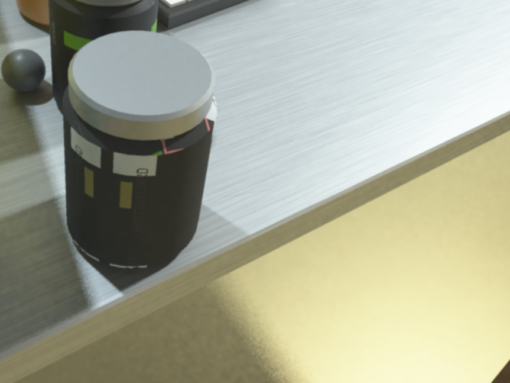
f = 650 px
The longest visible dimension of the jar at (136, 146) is 0.124 metres.
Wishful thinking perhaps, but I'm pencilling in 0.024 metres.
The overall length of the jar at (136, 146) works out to 0.124 metres.
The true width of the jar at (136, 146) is 0.07 metres.
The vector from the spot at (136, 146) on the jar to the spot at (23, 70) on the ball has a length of 0.172 metres.
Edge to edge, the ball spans 0.028 metres.
